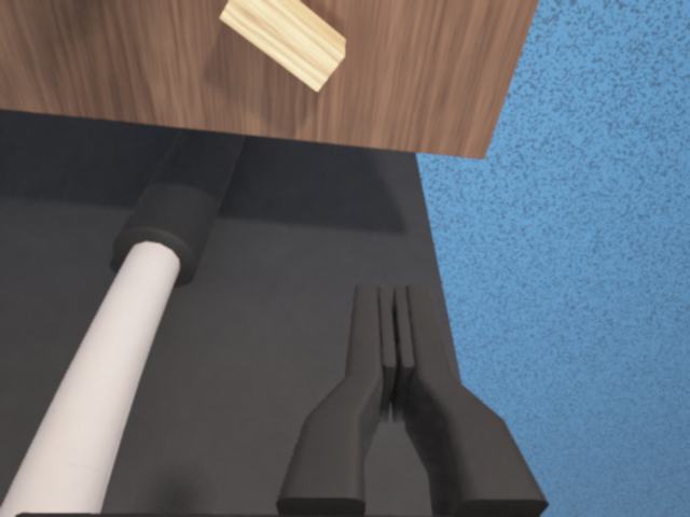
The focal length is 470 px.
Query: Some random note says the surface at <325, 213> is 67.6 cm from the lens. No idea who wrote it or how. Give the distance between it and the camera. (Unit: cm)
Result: about 67.9 cm
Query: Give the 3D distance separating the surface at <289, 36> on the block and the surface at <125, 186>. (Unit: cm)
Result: about 43.9 cm
